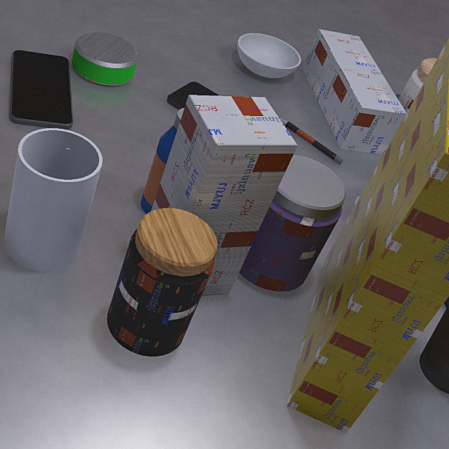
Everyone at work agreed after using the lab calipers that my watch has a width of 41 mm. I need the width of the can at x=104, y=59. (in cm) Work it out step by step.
Depth ≈ 95.2 cm
Edge pixels: (73, 51), (135, 67)
Size in pixels = √((135 - 73)² + (67 - 51)²) = 64 px
Focal length ≈ 730 px
True size = depth · size in pixels / focal length = 95.2 · 64 / 730 = 8.3 cm
